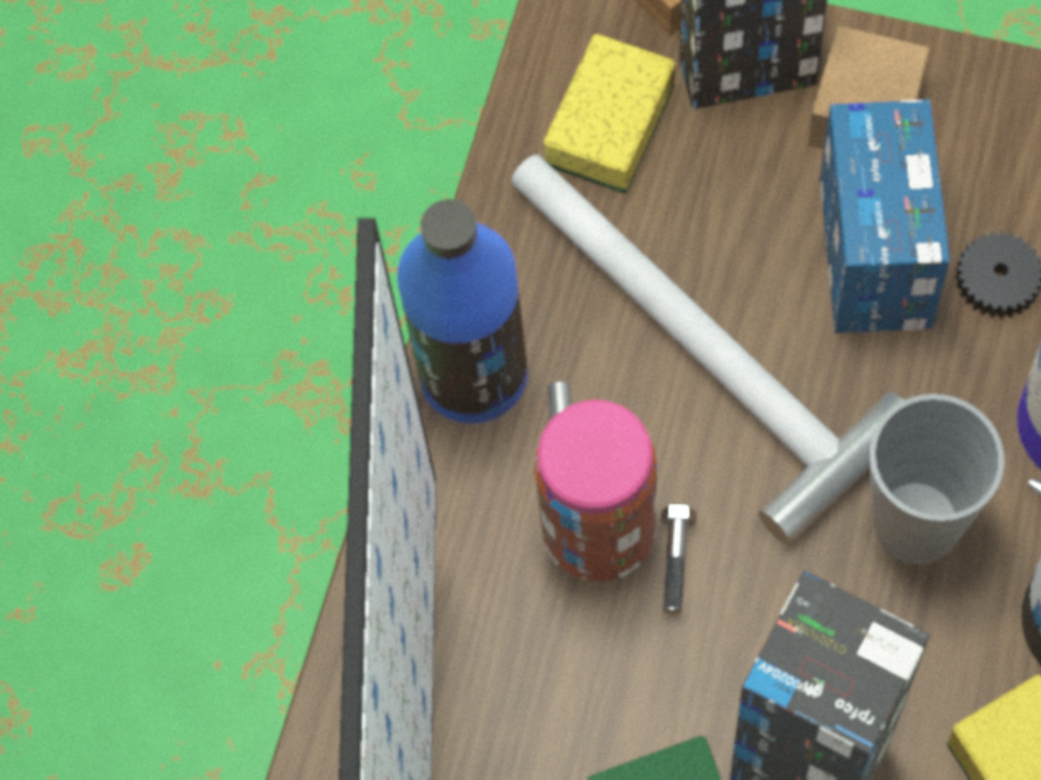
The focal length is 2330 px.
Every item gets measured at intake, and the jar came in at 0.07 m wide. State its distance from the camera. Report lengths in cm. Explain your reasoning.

Physical size: about 7.0 cm (your figure)
Edge pixels: (537, 490), (655, 490)
Apparent size = 655 - 537 = 118 px
Distance from the camera = focal length * physical size / apparent size = 2330 * 7.0 / 118 = 138.2 cm
